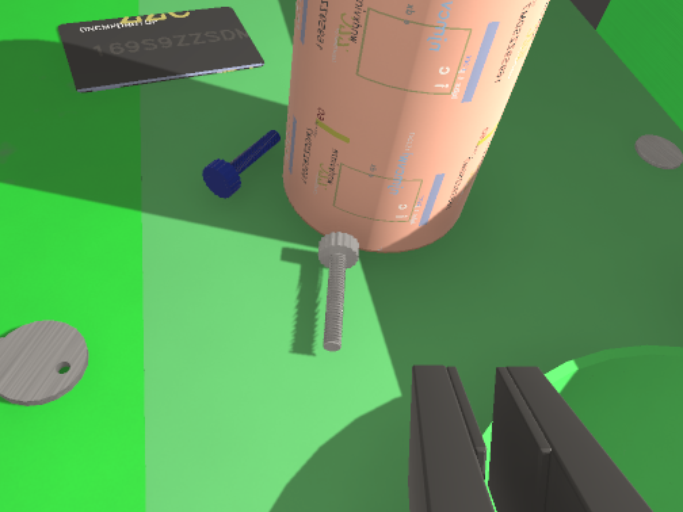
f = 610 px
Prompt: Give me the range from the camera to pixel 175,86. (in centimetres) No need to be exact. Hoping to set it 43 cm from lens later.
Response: 27

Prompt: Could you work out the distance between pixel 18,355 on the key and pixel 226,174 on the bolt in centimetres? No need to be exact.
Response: 9

